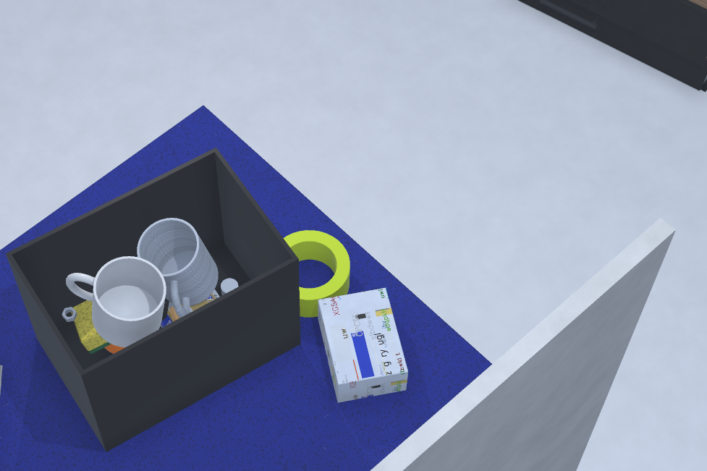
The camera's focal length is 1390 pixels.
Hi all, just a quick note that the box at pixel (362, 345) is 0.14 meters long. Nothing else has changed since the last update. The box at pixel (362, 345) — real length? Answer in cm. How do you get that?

Physical span = 14.0 cm (as stated)
No estimate is needed, so the answer is 14.0 cm.
